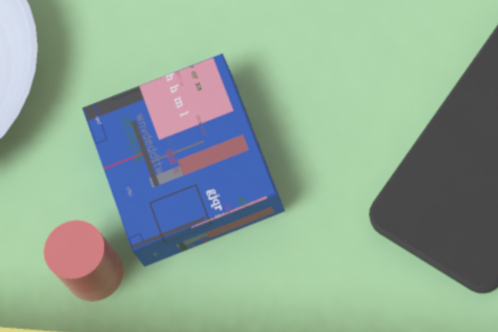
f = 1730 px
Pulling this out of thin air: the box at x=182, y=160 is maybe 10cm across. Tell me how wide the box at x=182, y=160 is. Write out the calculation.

Distance from the camera ≈ 82.5 cm
Edges: (110, 188), (254, 132)
Size in pixels = √((254 - 110)² + (188 - 132)²) = 155 px
Real size = distance from the camera · size in pixels / focal length = 82.5 · 155 / 1730 = 7.4 cm
